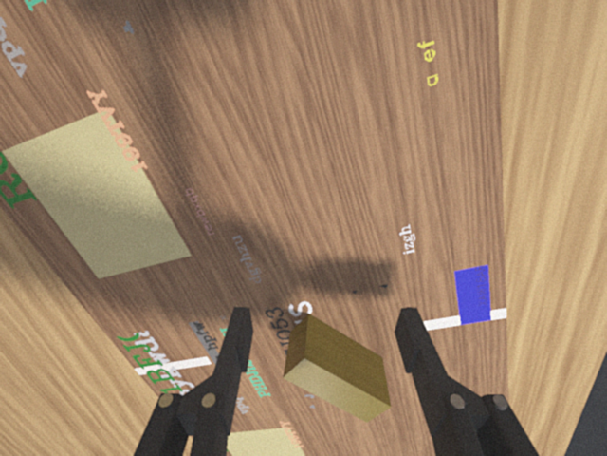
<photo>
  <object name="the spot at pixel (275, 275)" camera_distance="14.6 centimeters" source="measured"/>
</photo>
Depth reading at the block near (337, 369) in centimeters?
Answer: 13.8 cm
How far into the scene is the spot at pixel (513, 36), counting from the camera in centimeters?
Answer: 9.4 cm
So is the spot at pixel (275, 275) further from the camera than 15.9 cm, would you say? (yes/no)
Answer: no
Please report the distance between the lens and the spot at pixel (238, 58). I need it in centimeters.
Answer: 10.4 cm
